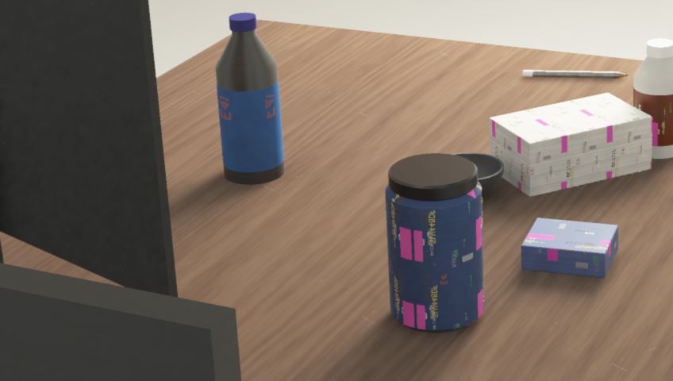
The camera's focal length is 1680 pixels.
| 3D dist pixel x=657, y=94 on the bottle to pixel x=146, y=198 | 78 centimeters. |
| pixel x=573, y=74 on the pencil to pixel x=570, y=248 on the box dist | 57 centimeters. |
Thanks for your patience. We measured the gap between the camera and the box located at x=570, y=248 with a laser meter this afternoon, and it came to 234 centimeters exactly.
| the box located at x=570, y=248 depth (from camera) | 234 centimeters. |
